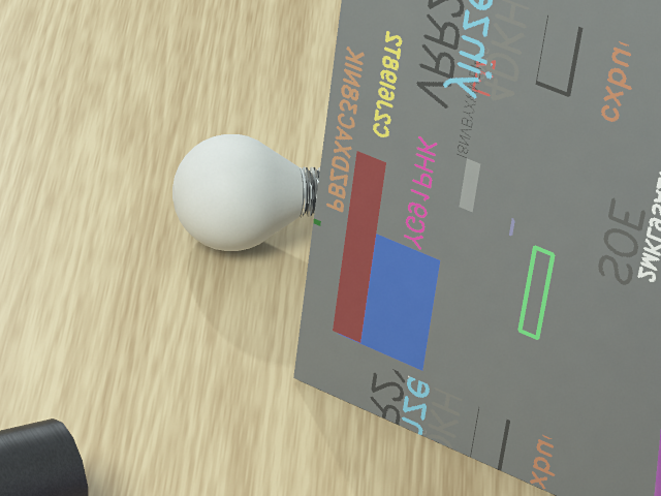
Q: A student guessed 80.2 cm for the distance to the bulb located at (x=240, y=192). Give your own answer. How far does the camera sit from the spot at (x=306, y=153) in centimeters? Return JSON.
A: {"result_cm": 78.3}
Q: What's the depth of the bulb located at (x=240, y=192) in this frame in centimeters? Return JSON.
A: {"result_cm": 71.7}
